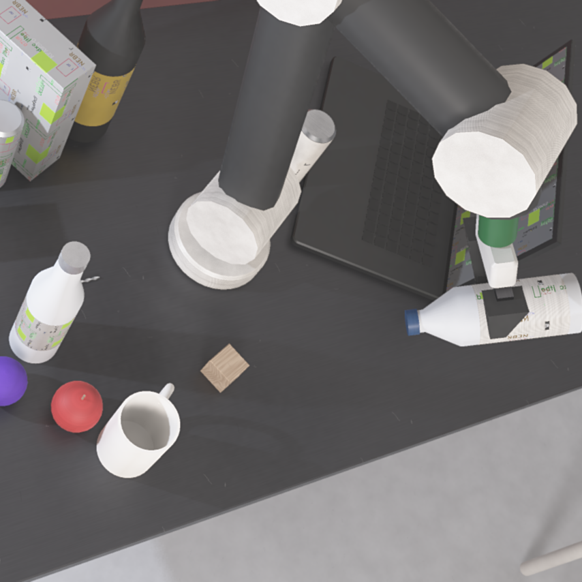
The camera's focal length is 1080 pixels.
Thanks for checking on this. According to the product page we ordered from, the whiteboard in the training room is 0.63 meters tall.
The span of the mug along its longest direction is 0.11 meters.
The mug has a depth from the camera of 1.3 meters.
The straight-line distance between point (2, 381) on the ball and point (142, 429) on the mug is 0.19 meters.
